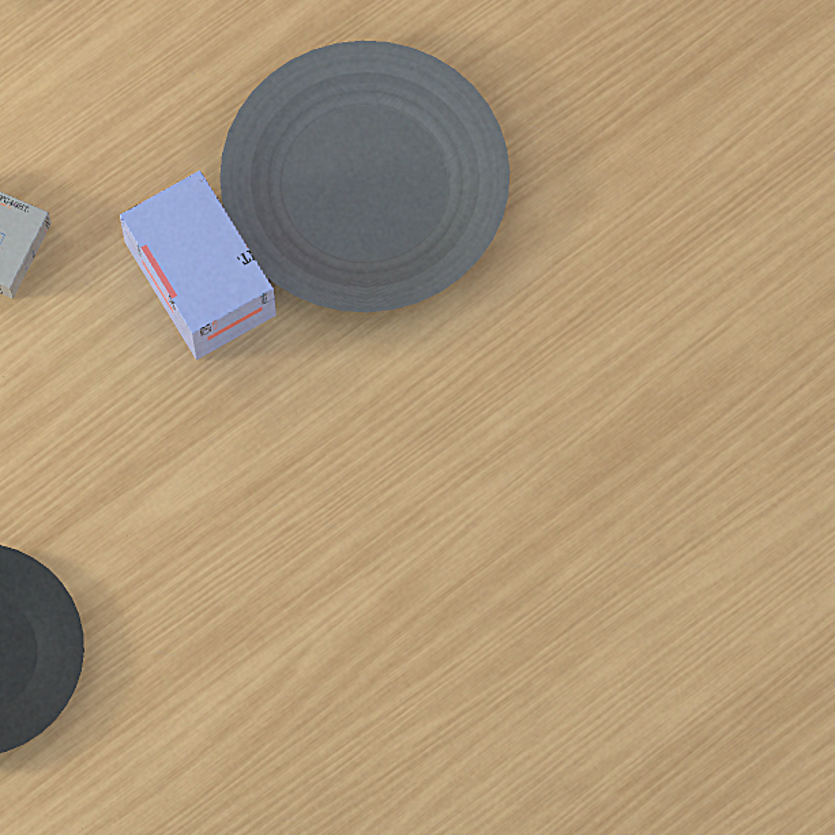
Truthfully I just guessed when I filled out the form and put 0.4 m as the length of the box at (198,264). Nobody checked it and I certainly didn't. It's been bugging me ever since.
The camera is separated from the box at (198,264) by 3.51 m.
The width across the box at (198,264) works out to 0.08 m.
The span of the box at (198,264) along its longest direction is 0.13 m.
